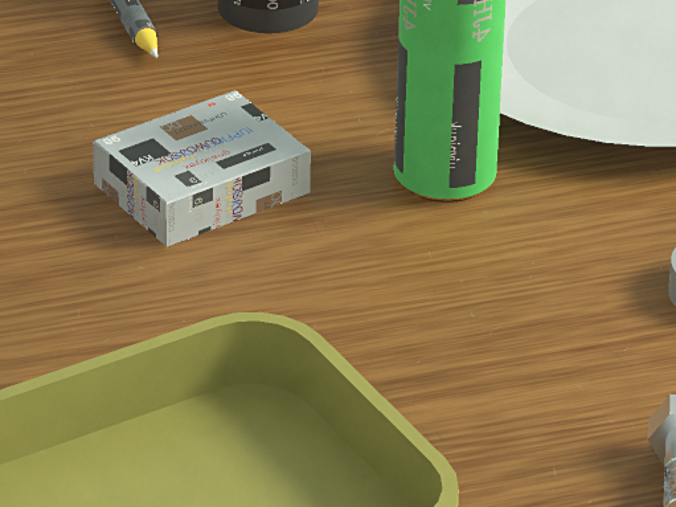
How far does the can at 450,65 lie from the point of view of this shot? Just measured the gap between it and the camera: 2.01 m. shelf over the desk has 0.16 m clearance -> 2.01 m
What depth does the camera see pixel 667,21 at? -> roughly 2.23 m
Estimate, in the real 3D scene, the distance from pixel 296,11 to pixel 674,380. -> roughly 0.41 m
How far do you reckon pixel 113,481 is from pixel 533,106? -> roughly 0.42 m
